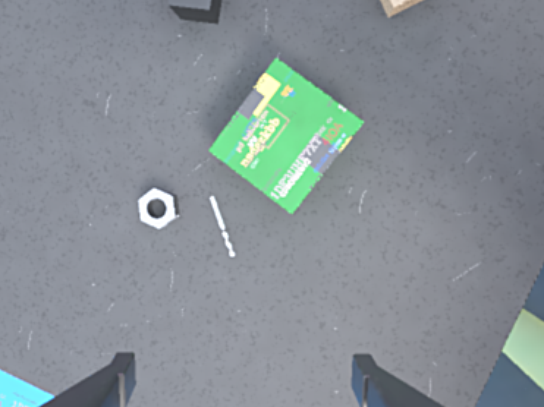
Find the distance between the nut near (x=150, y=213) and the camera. 47.1 cm.
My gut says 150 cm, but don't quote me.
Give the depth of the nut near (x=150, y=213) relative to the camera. 47.1 cm.
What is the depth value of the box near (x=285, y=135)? 41 cm.
